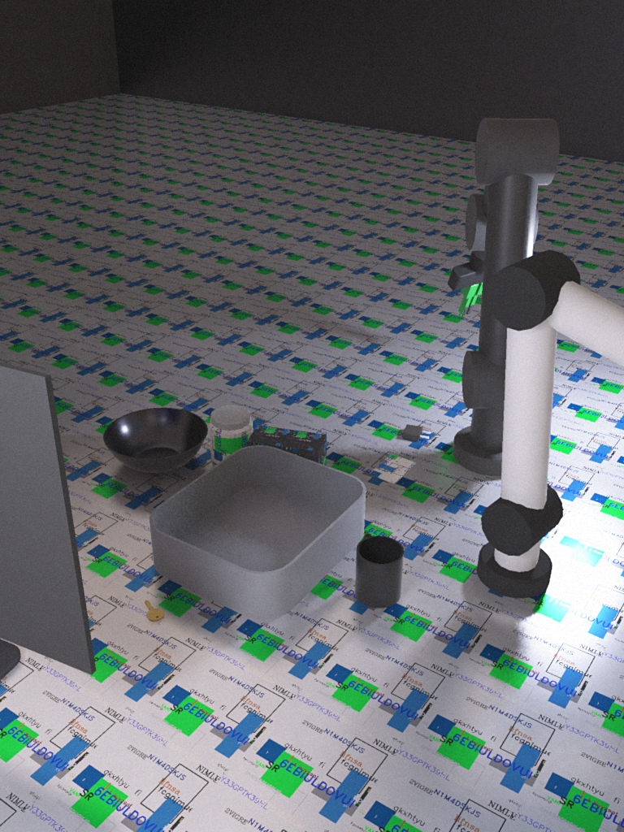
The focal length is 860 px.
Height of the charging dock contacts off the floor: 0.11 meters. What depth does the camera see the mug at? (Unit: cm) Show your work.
Physical size ≈ 6.6 cm
Edges: (356, 569), (402, 572)
Size in the image = sqrt((402 - 356)^2 + (572 - 569)^2) = 46 px
Distance from the camera = focal length * physical size / size in the image = 860 * 6.6 / 46 = 123.4 cm
